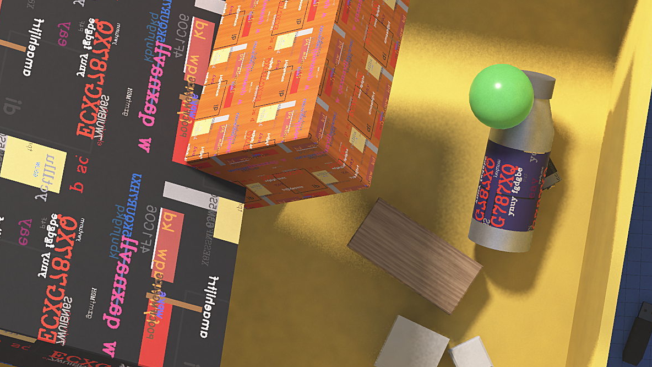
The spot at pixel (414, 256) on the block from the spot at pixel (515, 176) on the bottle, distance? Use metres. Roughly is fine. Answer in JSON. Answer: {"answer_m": 0.1}
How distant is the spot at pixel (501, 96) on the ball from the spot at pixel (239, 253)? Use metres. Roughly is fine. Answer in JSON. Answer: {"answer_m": 0.2}
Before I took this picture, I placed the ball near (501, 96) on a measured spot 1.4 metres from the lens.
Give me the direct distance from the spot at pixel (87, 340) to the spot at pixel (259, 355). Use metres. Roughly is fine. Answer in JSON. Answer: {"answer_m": 0.3}
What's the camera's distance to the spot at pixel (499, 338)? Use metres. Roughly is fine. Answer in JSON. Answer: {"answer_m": 1.5}
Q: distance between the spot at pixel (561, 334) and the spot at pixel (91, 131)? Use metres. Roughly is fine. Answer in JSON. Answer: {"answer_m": 0.4}
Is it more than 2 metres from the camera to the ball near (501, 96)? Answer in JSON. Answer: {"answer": false}
